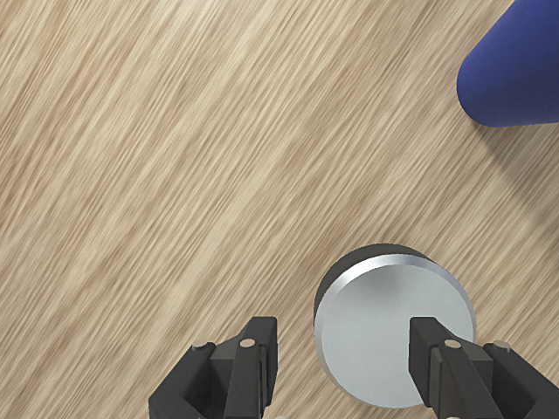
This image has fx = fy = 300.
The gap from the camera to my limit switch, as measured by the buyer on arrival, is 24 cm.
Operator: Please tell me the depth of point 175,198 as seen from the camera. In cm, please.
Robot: Around 18.8 centimeters
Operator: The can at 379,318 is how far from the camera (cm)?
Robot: Around 14.5 centimeters
